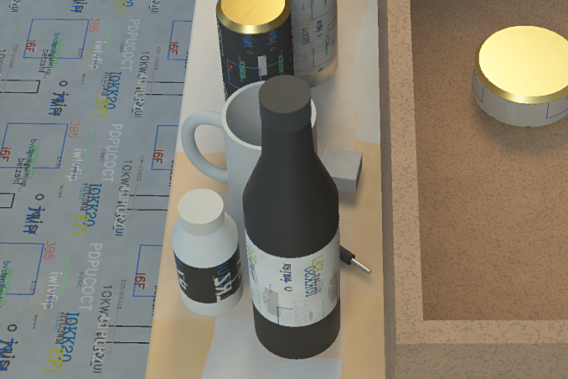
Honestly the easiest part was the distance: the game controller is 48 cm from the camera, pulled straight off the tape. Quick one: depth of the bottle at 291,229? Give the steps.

Physical span ≈ 5.8 cm
Edges: (244, 221), (339, 213)
Apparent span = √((339 − 244)² + (221 − 213)²) = 95 px
Focal length ≈ 1400 px
Depth = focal length × physical span ÷ apparent span = 1400 × 5.8 ÷ 95 = 85.5 cm
